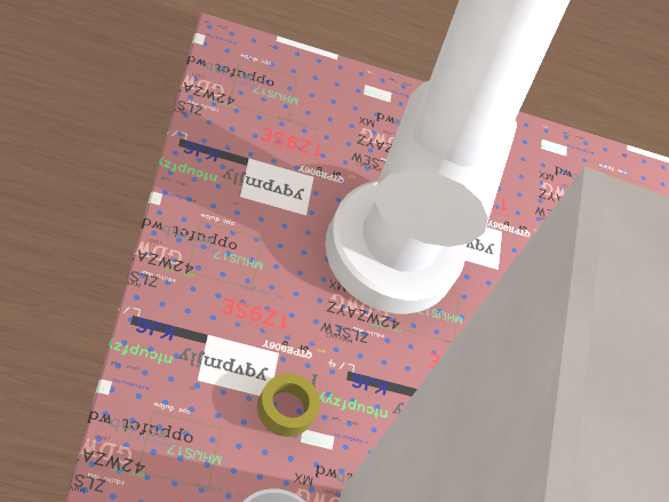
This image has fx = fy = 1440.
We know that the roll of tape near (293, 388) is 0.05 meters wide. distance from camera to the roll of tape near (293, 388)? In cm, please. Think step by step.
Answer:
Physical size ~ 5.0 cm (given)
Endpoints: (262, 391), (315, 418)
Size in pixels = sqrt((315 - 262)**2 + (418 - 391)**2) = 59 px
Distance = focal length * physical size / size in pixels = 1440 * 5.0 / 59 = 122.0 cm
